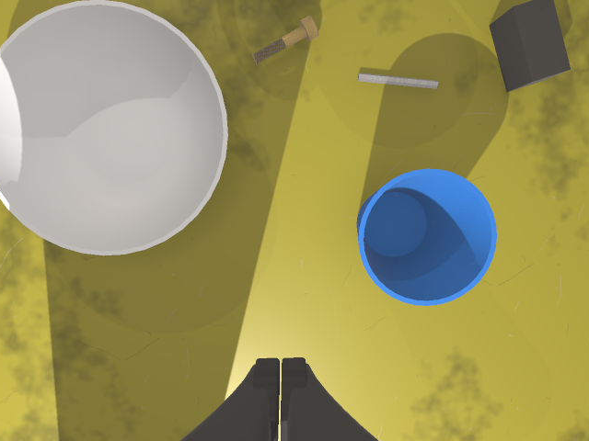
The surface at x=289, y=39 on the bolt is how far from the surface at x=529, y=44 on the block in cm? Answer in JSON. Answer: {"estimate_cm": 16}
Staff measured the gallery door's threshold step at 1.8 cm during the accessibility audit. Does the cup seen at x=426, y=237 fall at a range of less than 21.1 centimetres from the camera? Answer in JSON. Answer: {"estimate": false}
